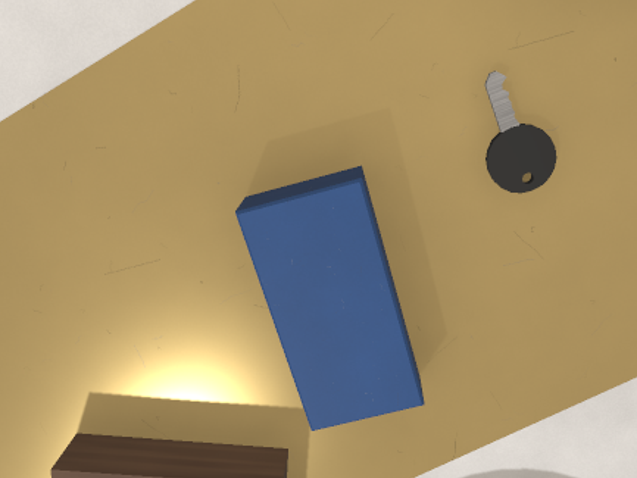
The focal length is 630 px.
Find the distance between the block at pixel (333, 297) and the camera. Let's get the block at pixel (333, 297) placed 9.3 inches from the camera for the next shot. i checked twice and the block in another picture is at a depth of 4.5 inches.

about 8.6 inches

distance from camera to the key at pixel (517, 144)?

about 8.5 inches

